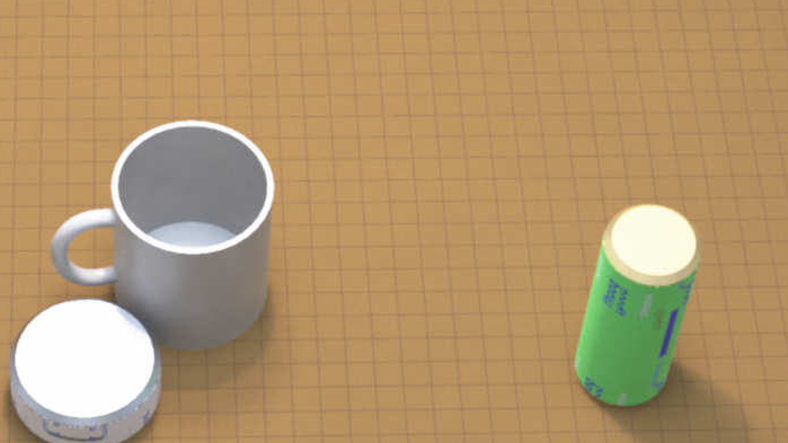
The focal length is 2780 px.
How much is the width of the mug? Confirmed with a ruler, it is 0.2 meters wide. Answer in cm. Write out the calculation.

True span: about 20.0 cm (from the question)
So the width is 20.0 cm.
